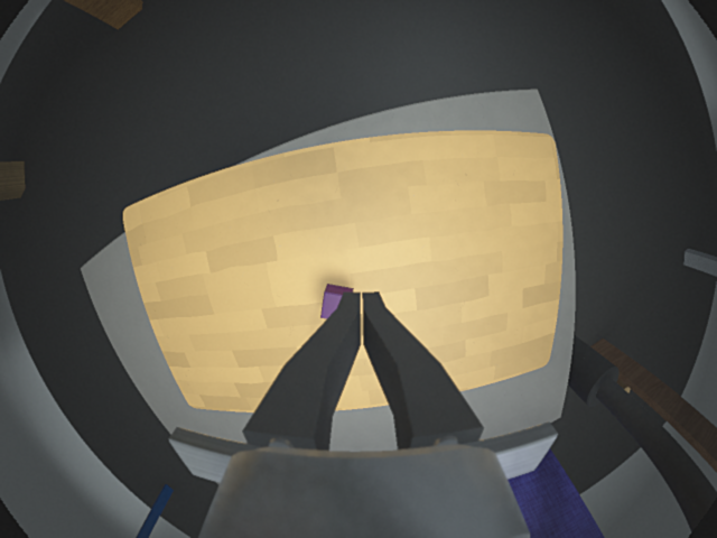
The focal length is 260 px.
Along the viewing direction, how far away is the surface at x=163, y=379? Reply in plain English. It's about 0.309 m away.
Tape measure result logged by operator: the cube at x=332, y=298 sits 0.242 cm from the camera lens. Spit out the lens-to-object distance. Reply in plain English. I think there's been a mix-up: it looks like 0.242 m, not 0.242 cm.
